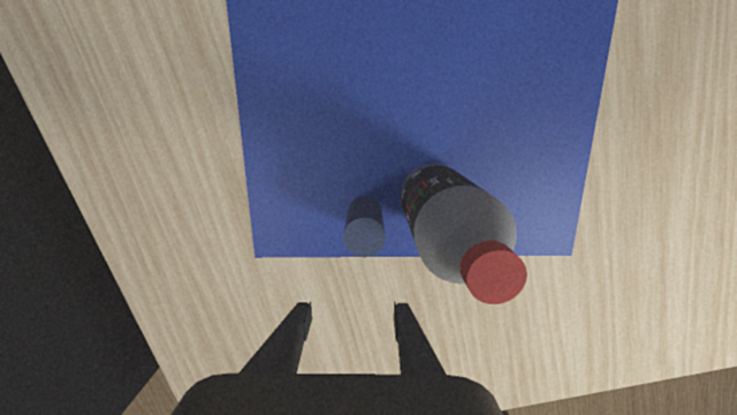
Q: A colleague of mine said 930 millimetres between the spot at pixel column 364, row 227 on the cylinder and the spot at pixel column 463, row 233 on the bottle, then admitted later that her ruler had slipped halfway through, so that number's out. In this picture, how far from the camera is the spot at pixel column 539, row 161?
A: Approximately 317 millimetres.
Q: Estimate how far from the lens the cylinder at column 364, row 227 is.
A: The camera is 261 millimetres from the cylinder at column 364, row 227.
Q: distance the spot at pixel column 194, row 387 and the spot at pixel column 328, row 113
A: Estimated: 251 millimetres.
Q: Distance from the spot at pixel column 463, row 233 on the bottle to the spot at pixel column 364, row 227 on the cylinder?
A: I'd say 95 millimetres.
